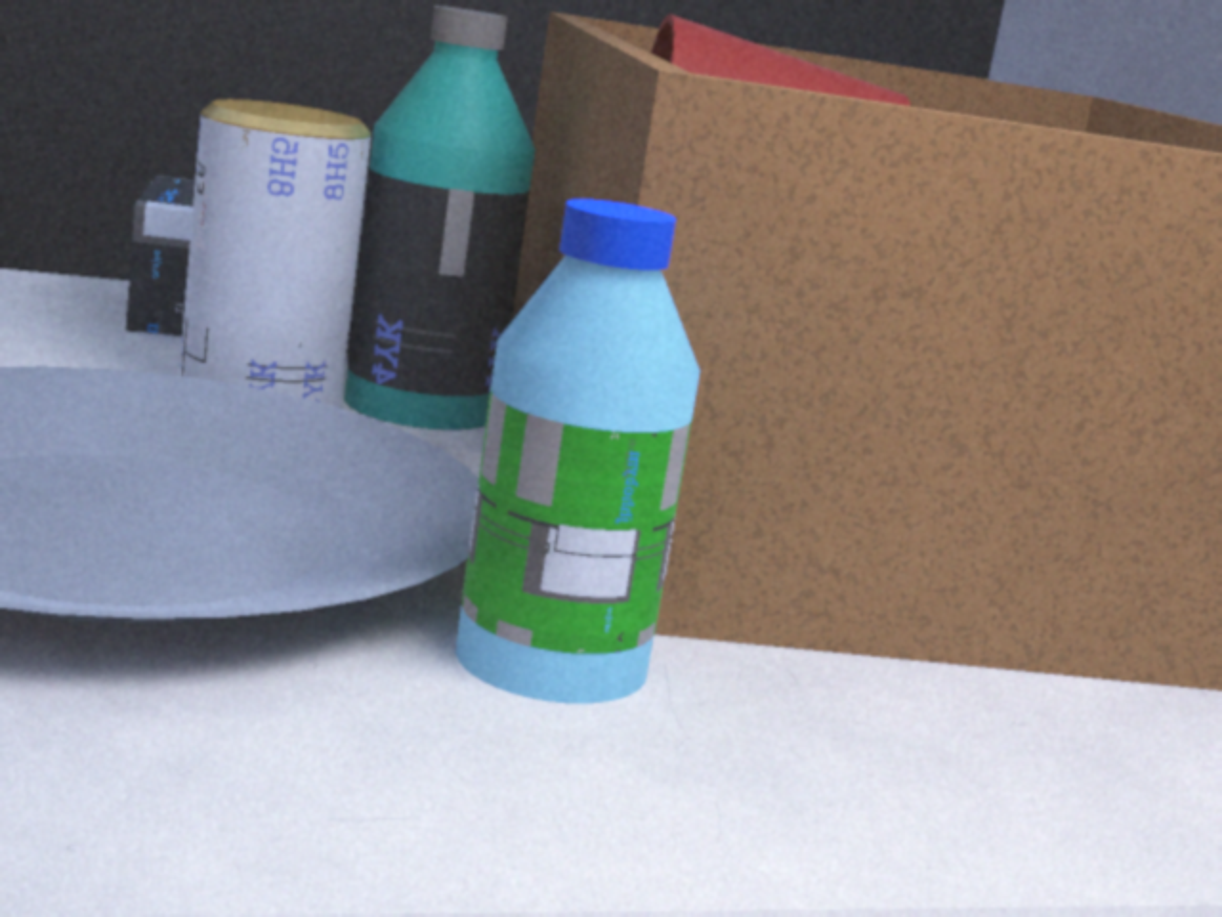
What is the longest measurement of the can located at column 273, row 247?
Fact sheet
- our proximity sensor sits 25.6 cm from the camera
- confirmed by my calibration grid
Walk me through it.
Depth ≈ 66.1 cm
Opposite edges: (256, 387), (288, 106)
Size in pixels = √((288 − 256)² + (387 − 106)²) = 283 px
Focal length ≈ 1680 px
Physical size = depth × size in pixels / focal length = 66.1 × 283 / 1680 = 11.1 cm
